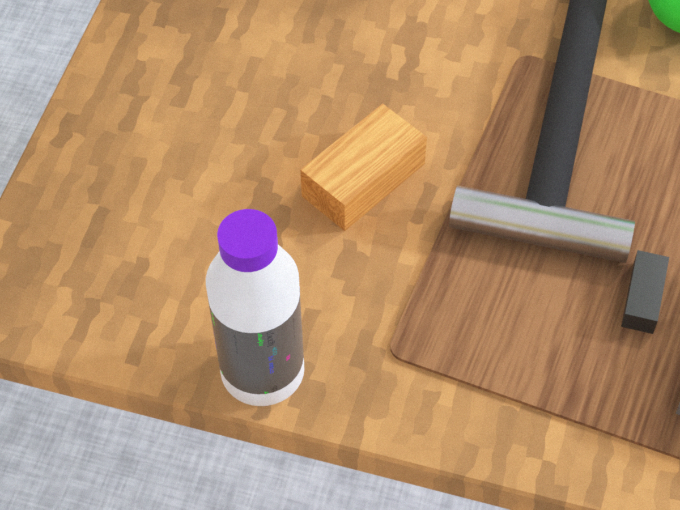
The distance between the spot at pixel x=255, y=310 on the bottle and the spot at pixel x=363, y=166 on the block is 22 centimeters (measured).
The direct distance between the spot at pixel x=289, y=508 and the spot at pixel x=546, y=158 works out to 107 centimeters.
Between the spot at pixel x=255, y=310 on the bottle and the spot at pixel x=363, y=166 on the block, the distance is 22 centimeters.
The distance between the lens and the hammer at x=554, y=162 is 108 centimeters.
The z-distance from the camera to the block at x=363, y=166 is 108 centimeters.
